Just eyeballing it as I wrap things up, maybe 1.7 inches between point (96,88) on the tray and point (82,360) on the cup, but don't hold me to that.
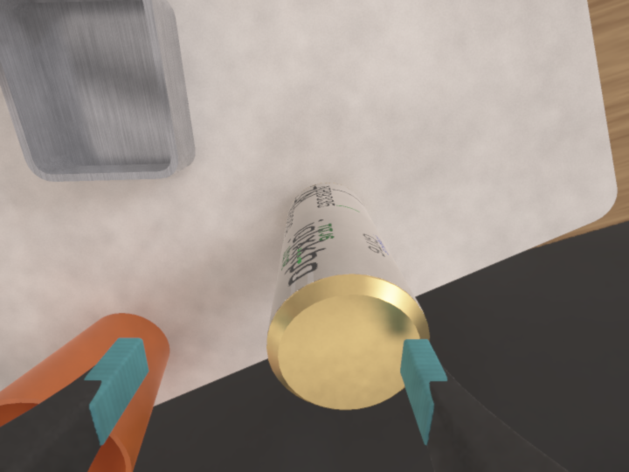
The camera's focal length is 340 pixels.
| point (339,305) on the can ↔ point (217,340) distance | 7.7 inches. |
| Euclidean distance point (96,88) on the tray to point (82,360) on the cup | 6.2 inches. |
